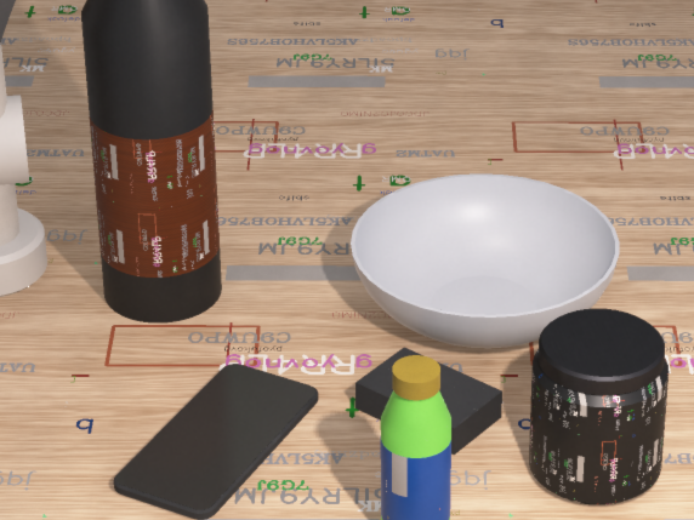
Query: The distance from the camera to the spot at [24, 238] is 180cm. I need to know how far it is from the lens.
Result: 180cm
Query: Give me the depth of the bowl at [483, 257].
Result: ~182cm
